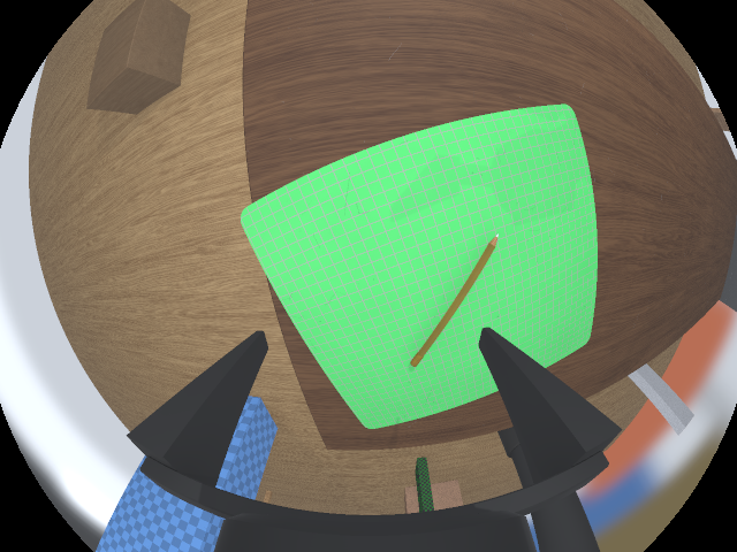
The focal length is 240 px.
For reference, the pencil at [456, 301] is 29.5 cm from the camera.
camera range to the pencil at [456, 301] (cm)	29.5
